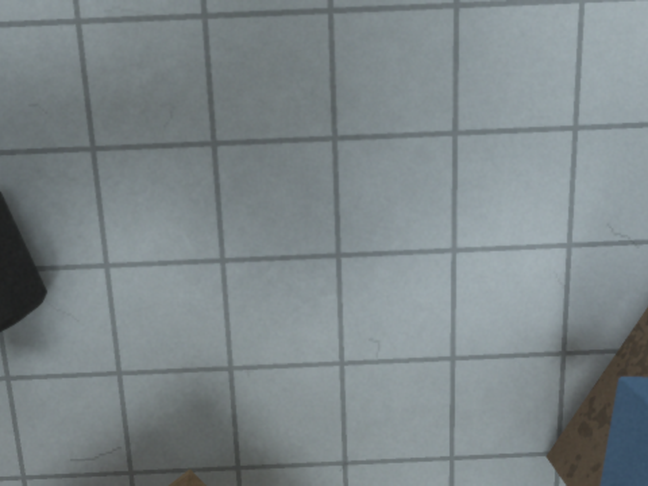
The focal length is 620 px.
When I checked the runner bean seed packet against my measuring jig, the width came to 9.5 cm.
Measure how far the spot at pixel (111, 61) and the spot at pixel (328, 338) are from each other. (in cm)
About 7.1 cm
